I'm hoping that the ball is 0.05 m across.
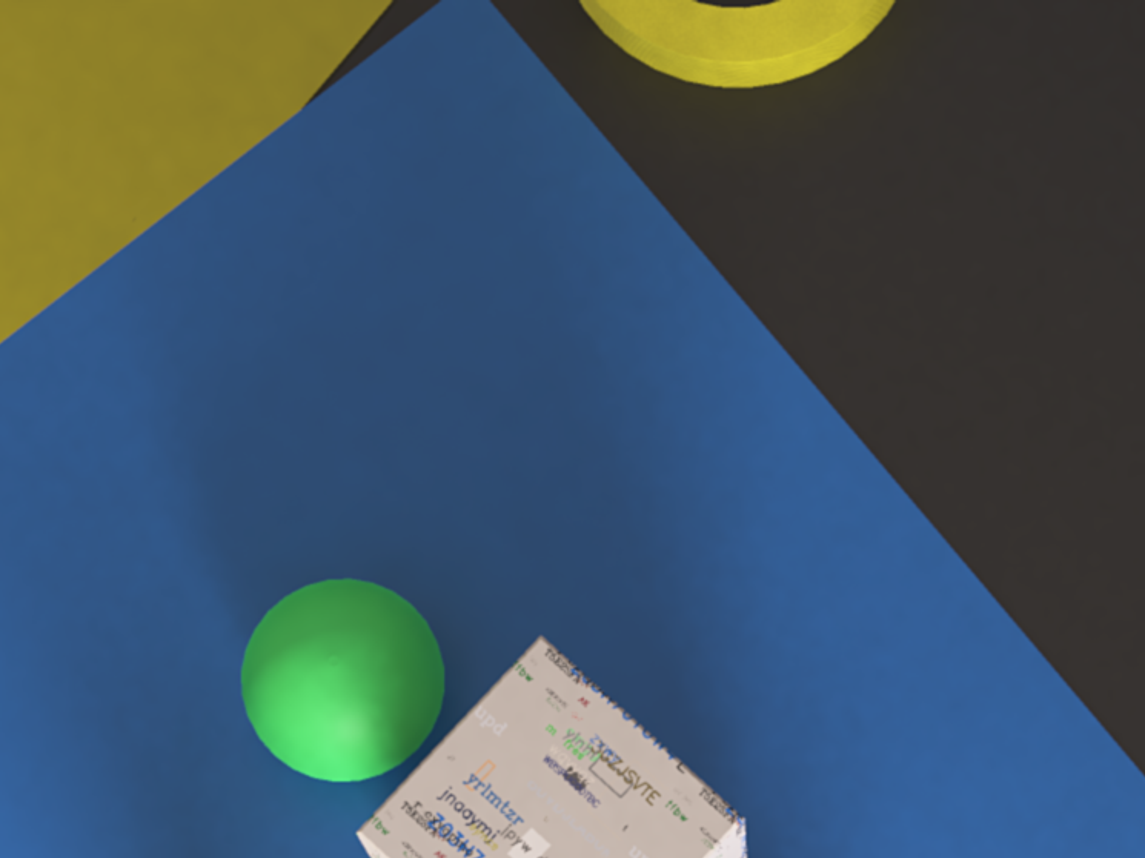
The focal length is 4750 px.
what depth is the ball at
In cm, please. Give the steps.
Real size ≈ 5.6 cm
Endpoints: (242, 680), (443, 680)
Size in pixels = 443 − 242 = 201 px
Depth = focal length × real size / size in pixels = 4750 × 5.6 / 201 = 132.3 cm
